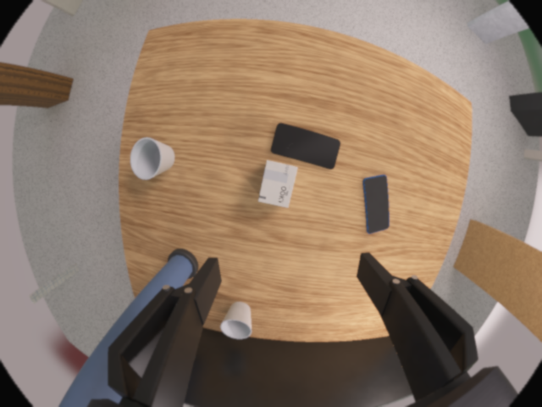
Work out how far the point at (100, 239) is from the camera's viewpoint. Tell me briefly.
Somewhere near 1.19 metres.

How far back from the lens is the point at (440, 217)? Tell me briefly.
Somewhere near 0.443 metres.

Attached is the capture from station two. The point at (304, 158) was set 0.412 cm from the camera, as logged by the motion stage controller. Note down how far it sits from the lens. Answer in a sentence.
About 0.412 metres, going by the photo. Is 0.412 cm a typo?

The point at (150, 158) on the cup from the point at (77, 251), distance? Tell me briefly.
Close to 1.986 metres.

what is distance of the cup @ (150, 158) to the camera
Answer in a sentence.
It's 0.405 metres away.

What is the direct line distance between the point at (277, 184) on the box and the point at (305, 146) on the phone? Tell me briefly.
Just about 0.111 metres.

